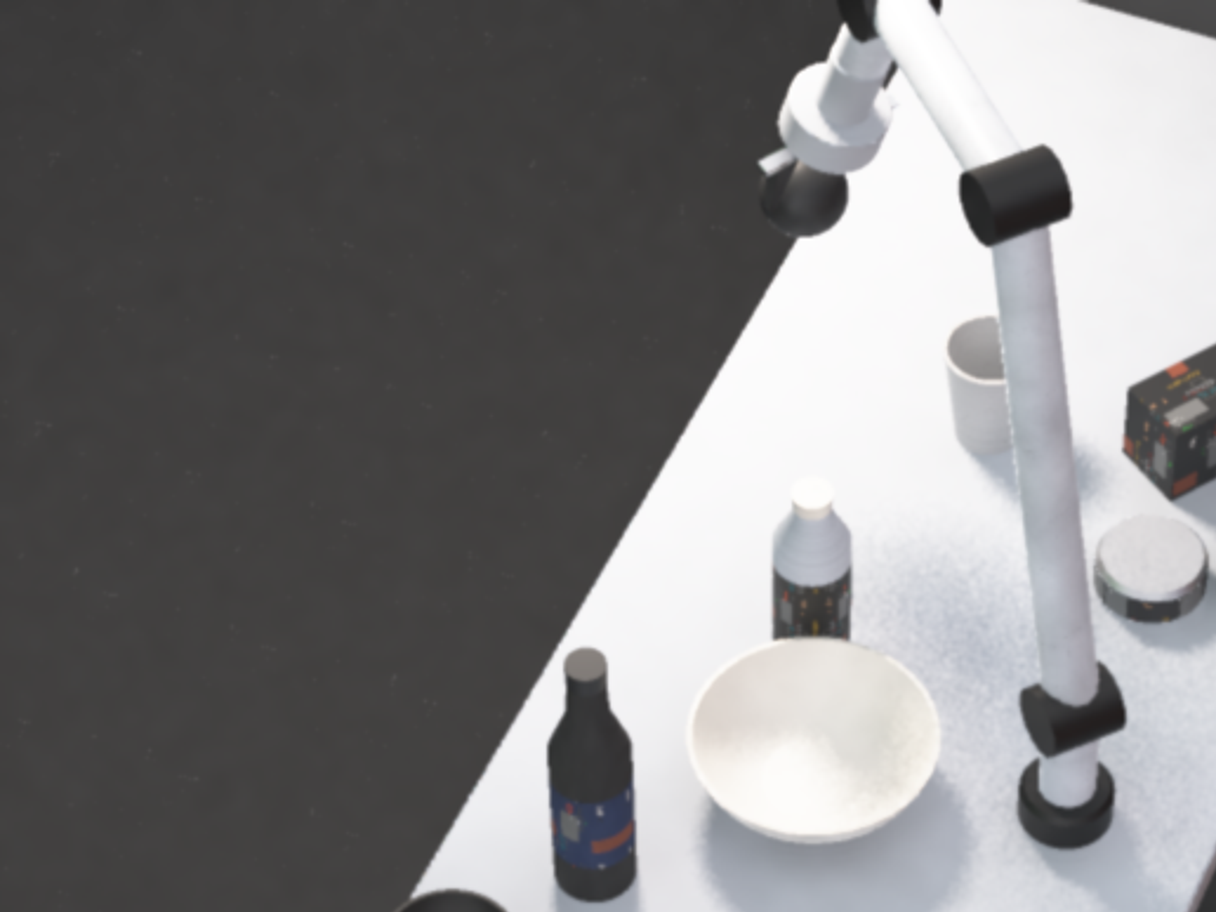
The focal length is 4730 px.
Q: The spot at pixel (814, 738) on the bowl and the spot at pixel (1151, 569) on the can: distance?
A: 0.9 ft
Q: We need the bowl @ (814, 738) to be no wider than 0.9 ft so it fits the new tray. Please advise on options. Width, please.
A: 0.6 ft
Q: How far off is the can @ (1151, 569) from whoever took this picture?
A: 11.5 ft
